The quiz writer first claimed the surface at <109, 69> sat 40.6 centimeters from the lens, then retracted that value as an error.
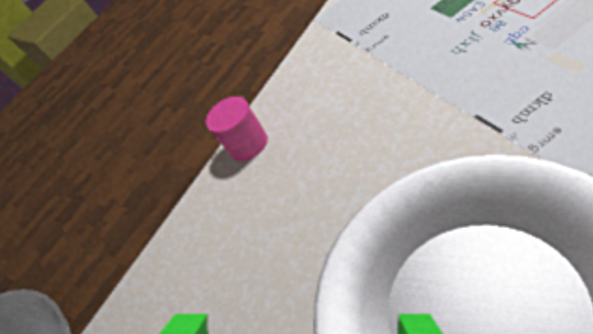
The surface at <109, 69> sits 54.8 centimeters from the camera.
